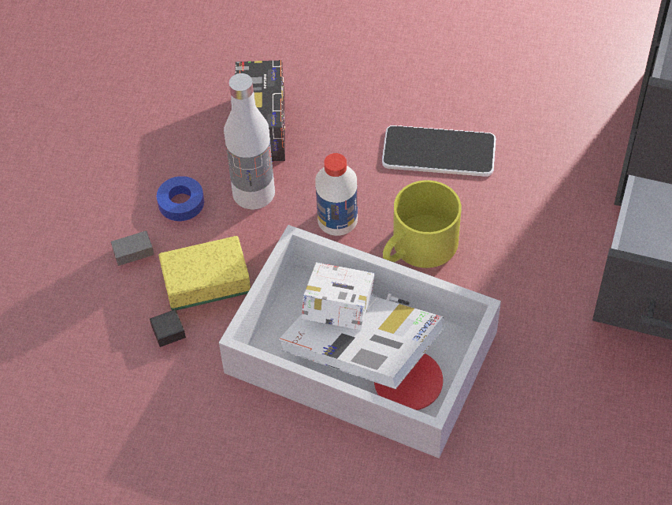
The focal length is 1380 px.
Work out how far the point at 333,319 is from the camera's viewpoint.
approximately 1.75 m

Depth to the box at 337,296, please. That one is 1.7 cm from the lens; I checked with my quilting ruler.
About 1.74 m, going by the photo. Is 1.7 cm a typo?

